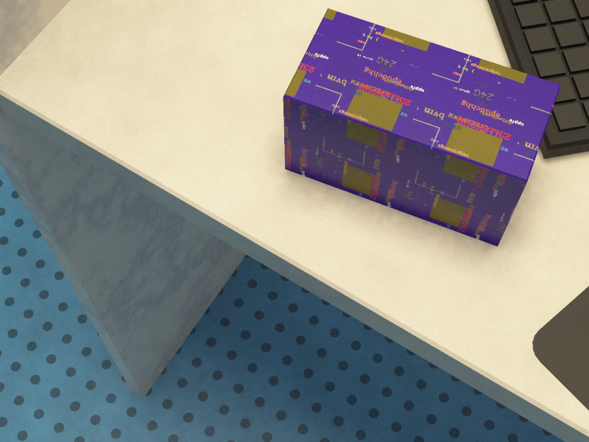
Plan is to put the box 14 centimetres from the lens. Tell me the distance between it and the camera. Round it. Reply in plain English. The depth is 48 centimetres.
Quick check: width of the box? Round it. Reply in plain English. I'd say 13 centimetres.
